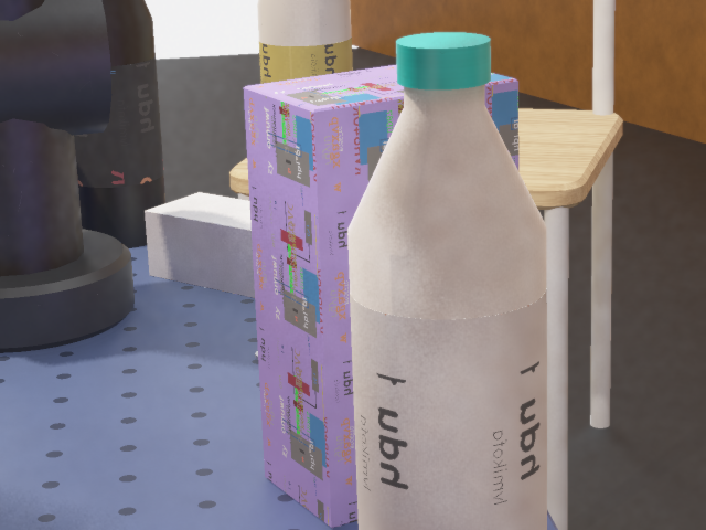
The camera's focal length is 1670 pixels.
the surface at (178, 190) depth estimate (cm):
380
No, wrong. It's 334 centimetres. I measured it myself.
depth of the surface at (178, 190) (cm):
334
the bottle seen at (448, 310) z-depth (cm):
46
